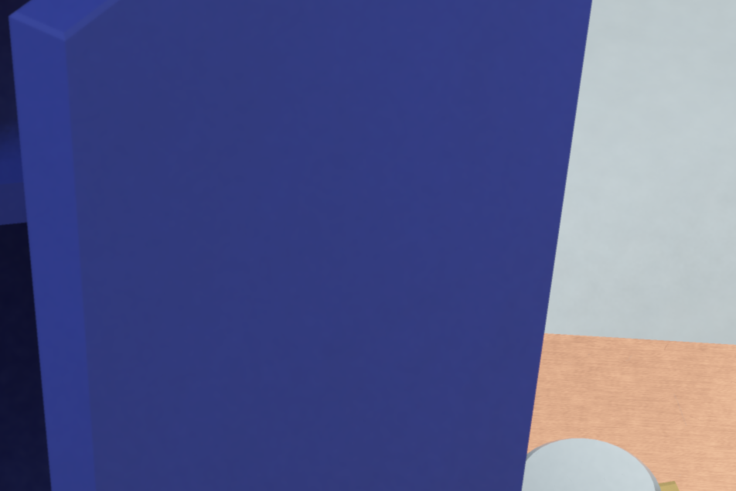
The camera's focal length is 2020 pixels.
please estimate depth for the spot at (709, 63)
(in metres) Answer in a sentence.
The camera is separated from the spot at (709, 63) by 2.605 m.

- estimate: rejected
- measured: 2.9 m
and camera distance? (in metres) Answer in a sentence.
The spot at (709, 63) sits 2.9 m from the camera.

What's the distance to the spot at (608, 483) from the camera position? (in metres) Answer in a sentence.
The spot at (608, 483) is at a depth of 1.082 m.

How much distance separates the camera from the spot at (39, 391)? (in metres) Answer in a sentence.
The depth of the spot at (39, 391) is 0.955 m.

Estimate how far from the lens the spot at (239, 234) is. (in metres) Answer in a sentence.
The camera is separated from the spot at (239, 234) by 0.544 m.

